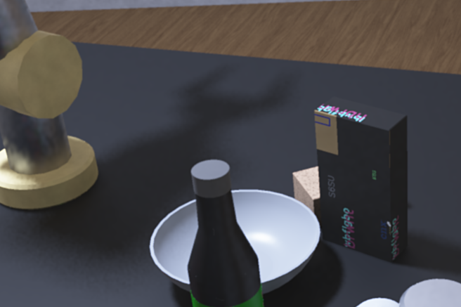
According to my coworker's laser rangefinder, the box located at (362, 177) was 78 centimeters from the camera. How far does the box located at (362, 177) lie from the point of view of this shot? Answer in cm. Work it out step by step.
Depth ≈ 78.0 cm, as given
No estimate is needed, so the answer is 78.0 cm.
